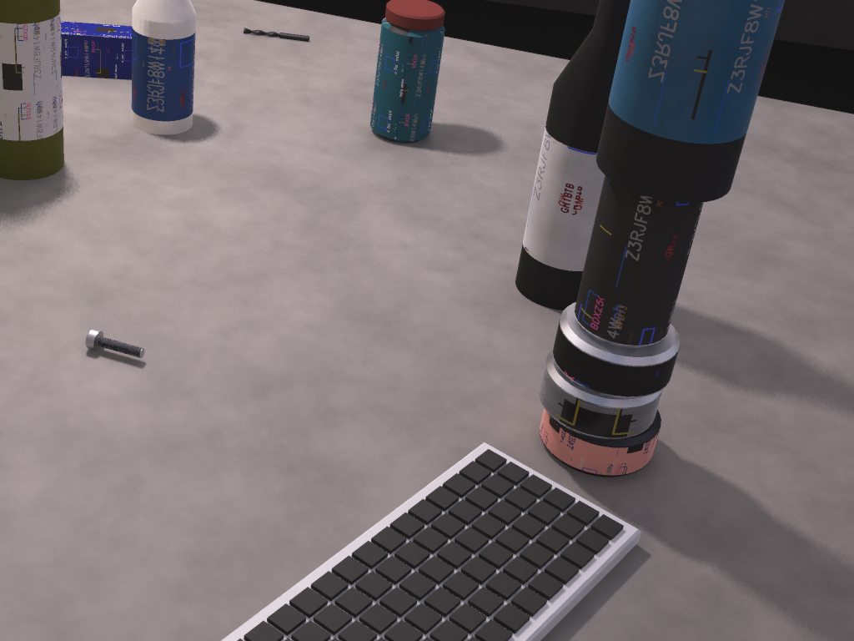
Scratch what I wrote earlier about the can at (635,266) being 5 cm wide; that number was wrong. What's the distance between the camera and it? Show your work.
Real size: about 6.5 cm
Endpoints: (587, 254), (682, 280)
Apparent size = sqrt((682 - 587)^2 + (280 - 254)^2) = 98 px
Focal length: about 1270 px
Depth = focal length * real size / apparent size = 1270 * 6.5 / 98 = 84.2 cm
